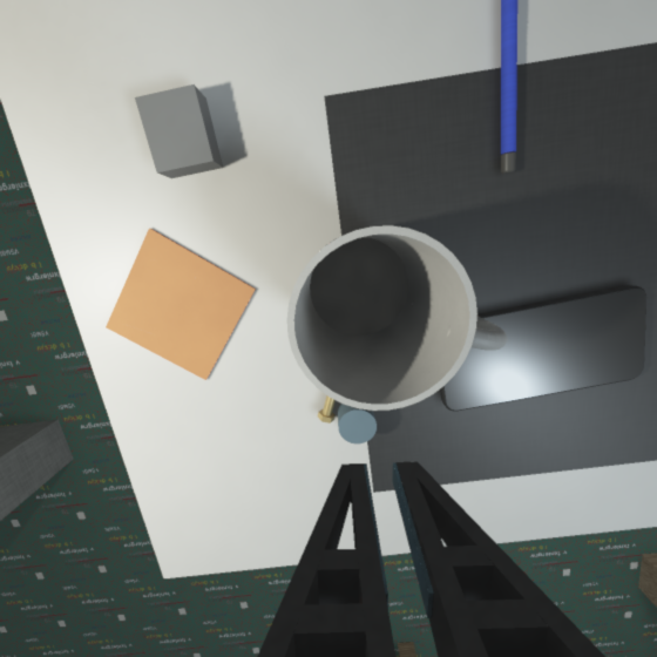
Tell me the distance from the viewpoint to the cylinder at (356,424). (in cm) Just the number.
25.5
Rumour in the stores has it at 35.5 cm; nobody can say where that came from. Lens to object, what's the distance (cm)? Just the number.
25.5
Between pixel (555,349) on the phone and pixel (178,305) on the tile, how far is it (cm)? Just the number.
28.7
